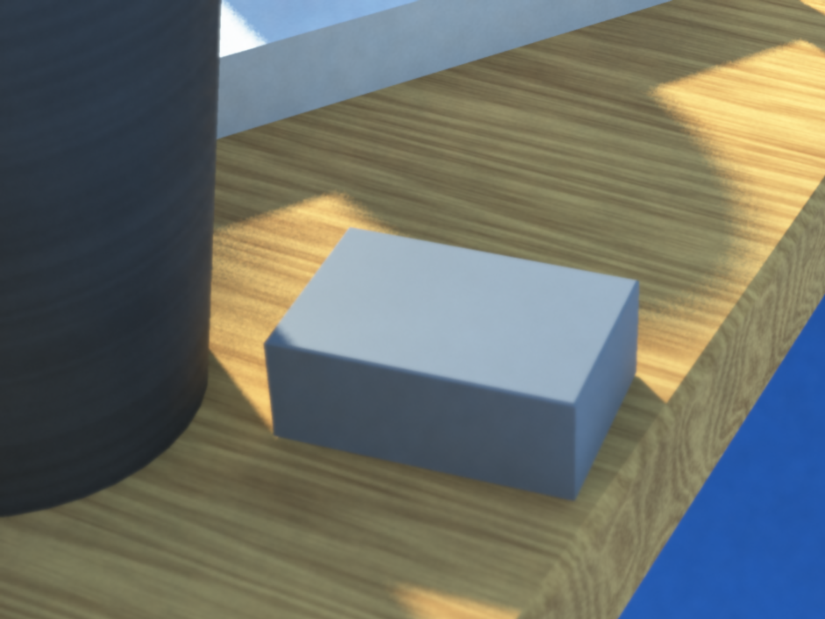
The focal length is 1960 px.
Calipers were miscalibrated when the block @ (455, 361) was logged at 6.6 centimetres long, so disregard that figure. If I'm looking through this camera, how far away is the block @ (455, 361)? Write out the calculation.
Physical size ≈ 5.5 cm
Edges: (280, 320), (624, 394)
Size in pixels = √((624 − 280)² + (394 − 320)²) = 352 px
Depth = focal length × physical size / size in pixels = 1960 × 5.5 / 352 = 30.6 cm
